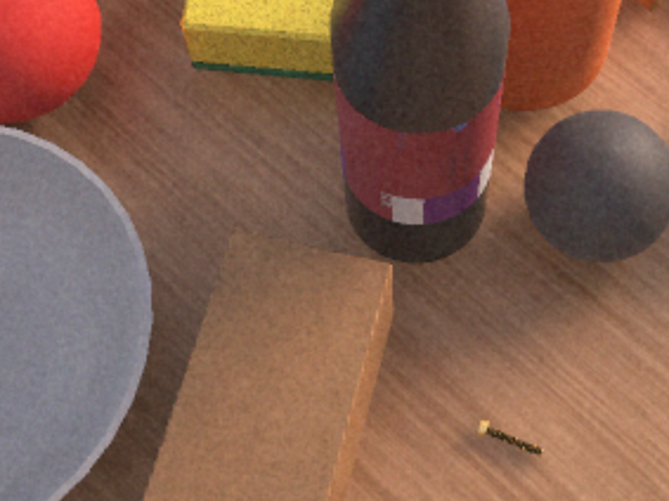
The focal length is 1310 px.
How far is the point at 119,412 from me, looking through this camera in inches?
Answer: 18.6 in or so.
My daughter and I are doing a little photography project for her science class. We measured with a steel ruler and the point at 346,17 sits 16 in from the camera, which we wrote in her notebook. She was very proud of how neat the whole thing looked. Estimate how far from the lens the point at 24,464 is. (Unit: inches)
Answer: The depth is 19.8 in.
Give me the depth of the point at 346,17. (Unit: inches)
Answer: You said it's 16 in.
